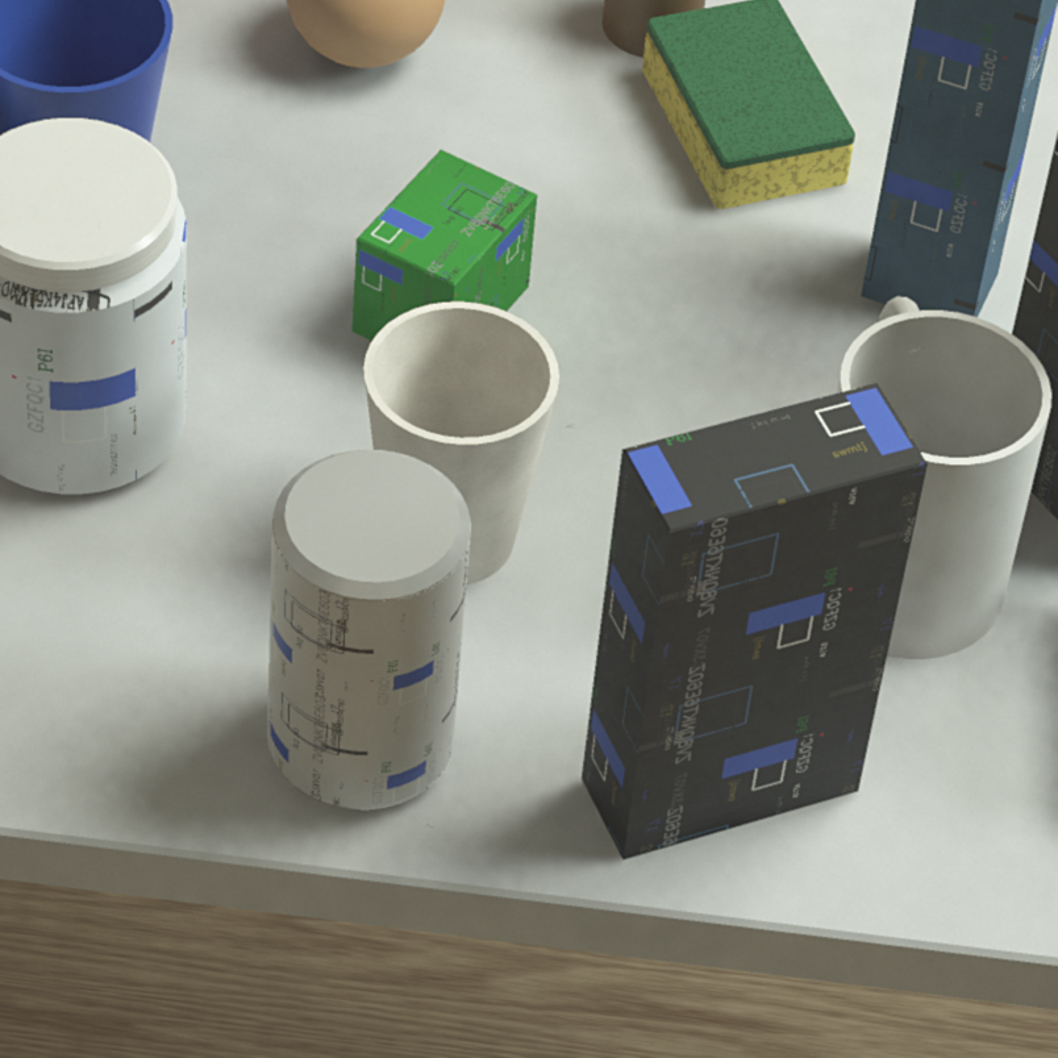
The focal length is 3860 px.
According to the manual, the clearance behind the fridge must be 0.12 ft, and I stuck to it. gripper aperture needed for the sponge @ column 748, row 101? Approximately 0.2 ft.
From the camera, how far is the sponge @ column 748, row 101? Its depth is about 5.1 ft.
